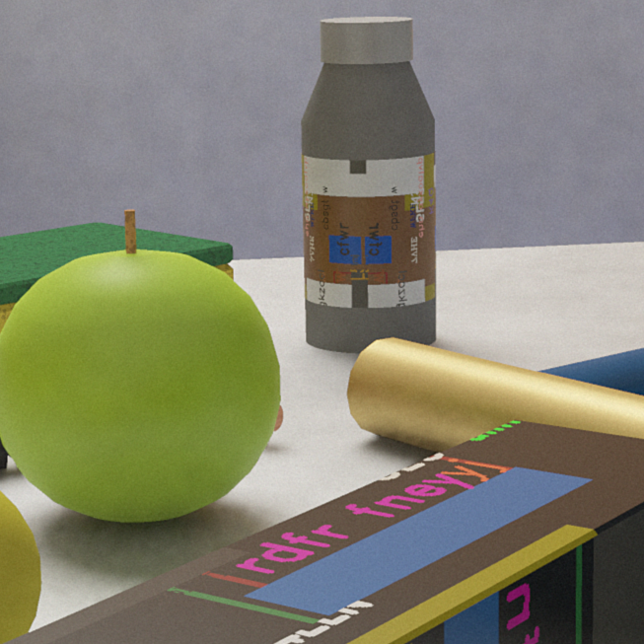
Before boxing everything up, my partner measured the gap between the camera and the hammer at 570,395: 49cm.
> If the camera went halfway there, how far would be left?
24.5cm
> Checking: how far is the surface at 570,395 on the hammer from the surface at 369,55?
18.7cm
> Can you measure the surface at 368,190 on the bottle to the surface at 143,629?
36.1cm
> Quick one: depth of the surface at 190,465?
45.6cm
